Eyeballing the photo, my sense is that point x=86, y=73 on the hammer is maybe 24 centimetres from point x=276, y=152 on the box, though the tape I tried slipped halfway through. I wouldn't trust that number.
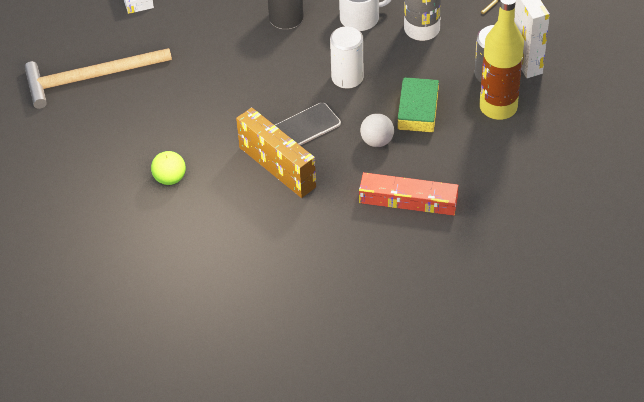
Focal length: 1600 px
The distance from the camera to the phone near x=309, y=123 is 322 centimetres.
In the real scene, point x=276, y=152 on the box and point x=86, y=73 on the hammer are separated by 49 centimetres, point to point.
